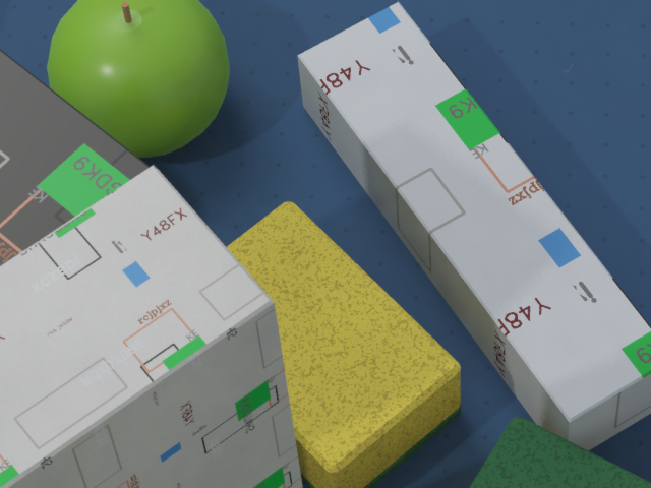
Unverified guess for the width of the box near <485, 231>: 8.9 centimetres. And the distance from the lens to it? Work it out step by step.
True size ≈ 5.4 cm
Edge pixels: (425, 273), (539, 185)
Size in pixels = √((539 − 425)² + (273 − 185)²) = 144 px
Focal length ≈ 2390 px
Depth = focal length × true size / size in pixels = 2390 × 5.4 / 144 = 89.6 cm
